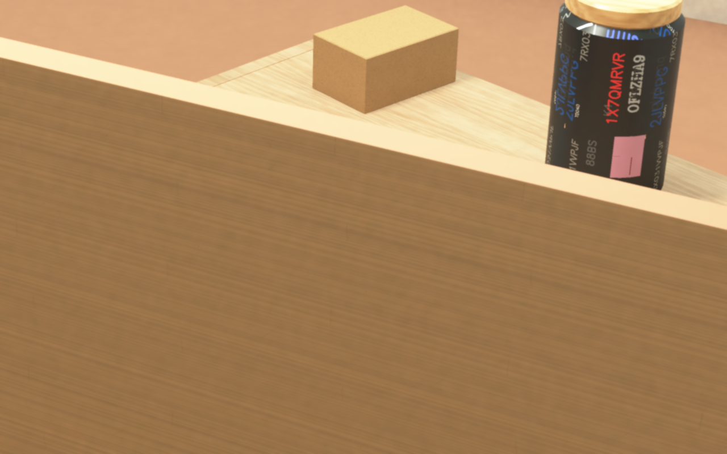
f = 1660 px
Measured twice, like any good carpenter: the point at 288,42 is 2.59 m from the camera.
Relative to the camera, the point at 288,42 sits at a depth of 2.59 m.
